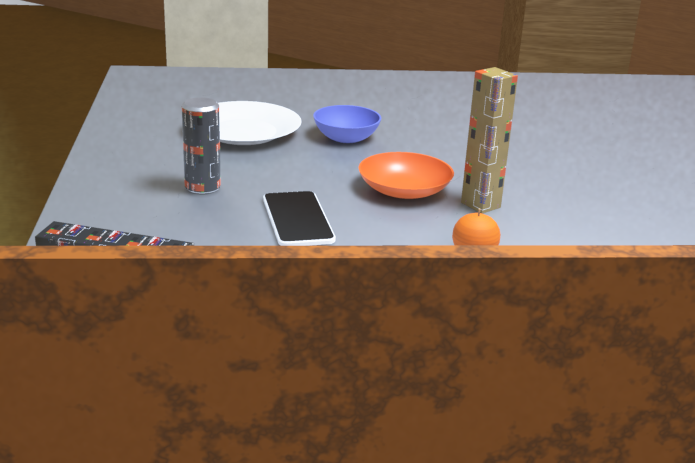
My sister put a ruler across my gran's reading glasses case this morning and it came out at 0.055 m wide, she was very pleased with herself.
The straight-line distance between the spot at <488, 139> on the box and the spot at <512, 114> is 0.048 m.
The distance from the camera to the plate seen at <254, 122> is 1.651 m.
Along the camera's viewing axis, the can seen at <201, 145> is 1.342 m out.
